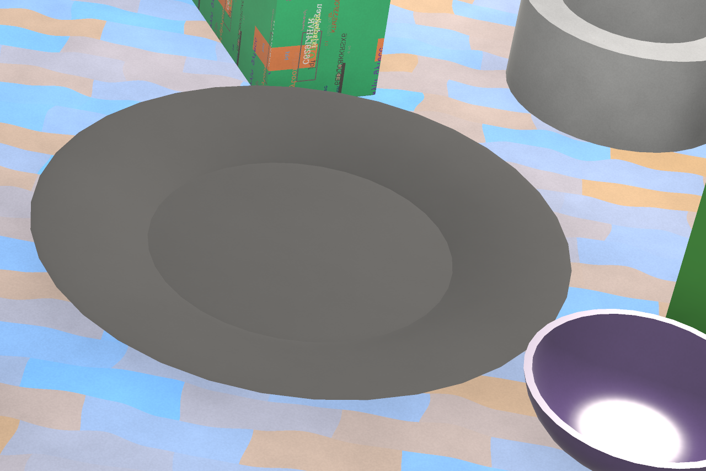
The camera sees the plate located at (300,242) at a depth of 68.4 centimeters.
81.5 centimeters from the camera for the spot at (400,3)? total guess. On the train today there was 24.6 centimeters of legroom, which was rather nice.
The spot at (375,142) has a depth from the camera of 74.2 centimeters.
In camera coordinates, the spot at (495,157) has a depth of 73.6 centimeters.
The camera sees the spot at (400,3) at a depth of 87.8 centimeters.
